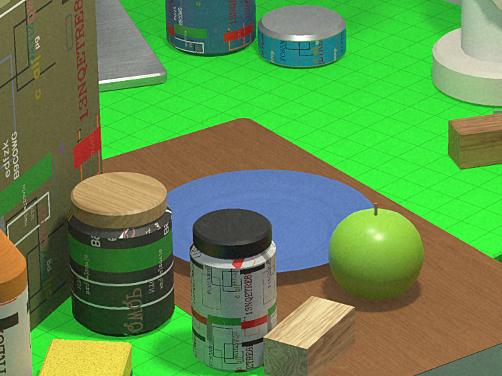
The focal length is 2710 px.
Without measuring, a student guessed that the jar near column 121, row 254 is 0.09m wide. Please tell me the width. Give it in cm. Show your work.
Depth ~ 210.6 cm
Edge pixels: (69, 256), (172, 252)
Apparent span = sqrt((172 - 69)**2 + (256 - 252)**2) = 103 px
Real span = depth * apparent span / focal length = 210.6 * 103 / 2710 = 8.0 cm
